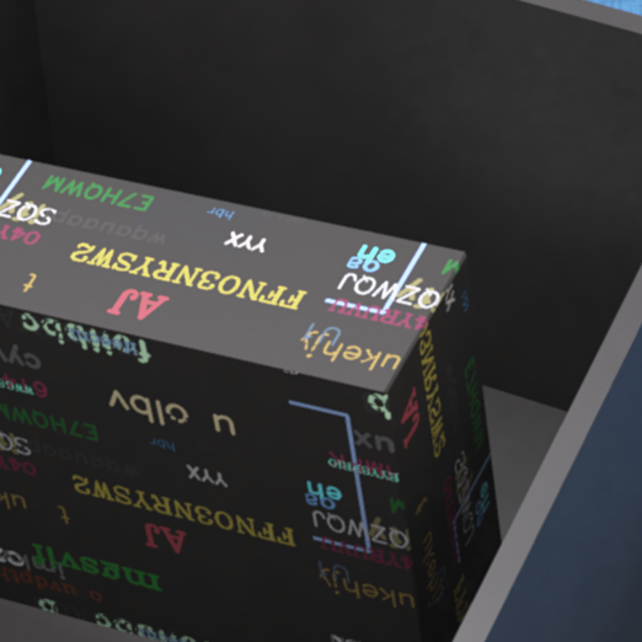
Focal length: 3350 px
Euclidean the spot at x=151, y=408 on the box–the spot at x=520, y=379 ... 28.1 cm
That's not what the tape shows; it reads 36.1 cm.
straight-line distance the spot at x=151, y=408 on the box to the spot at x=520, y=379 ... 36.1 cm
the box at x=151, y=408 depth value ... 138.9 cm
